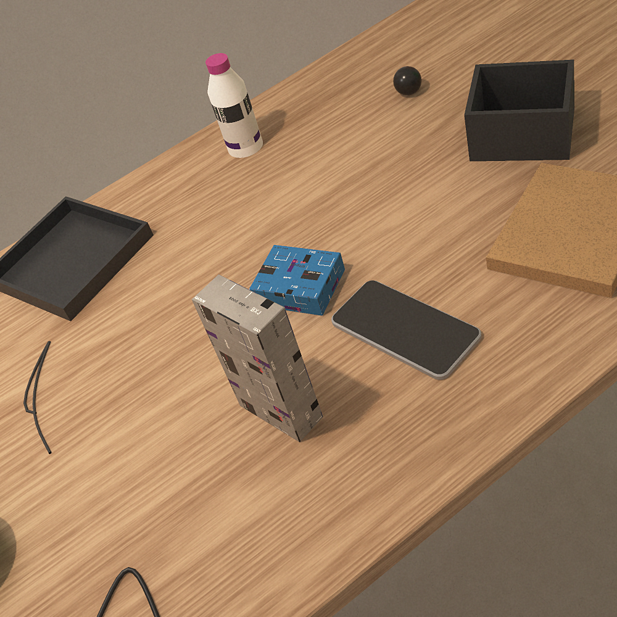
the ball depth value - 125.4 centimetres.
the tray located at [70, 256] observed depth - 119.9 centimetres.
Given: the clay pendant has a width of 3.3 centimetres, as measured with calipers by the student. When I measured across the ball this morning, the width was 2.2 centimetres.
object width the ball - 2.2 centimetres.
